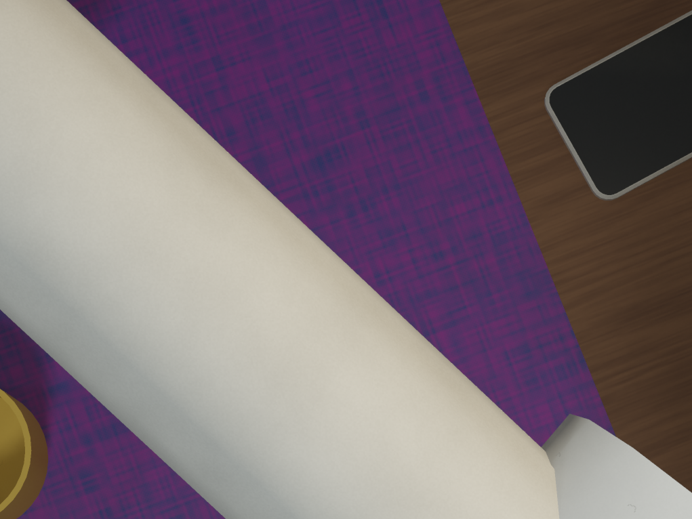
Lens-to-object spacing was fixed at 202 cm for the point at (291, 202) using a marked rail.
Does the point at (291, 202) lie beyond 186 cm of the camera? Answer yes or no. Yes.
